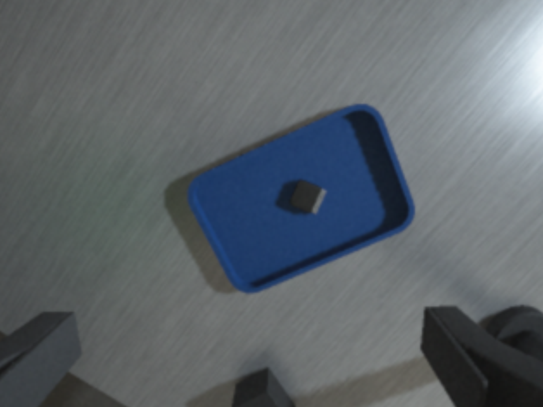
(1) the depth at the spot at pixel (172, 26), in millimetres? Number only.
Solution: 369
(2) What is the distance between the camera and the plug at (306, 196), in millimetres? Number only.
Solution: 391
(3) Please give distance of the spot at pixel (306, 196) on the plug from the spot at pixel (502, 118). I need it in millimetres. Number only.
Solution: 243
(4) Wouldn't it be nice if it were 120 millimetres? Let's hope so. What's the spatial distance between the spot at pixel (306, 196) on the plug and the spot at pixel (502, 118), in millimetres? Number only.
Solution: 243
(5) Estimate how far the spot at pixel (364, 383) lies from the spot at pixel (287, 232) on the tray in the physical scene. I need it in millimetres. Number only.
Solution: 245
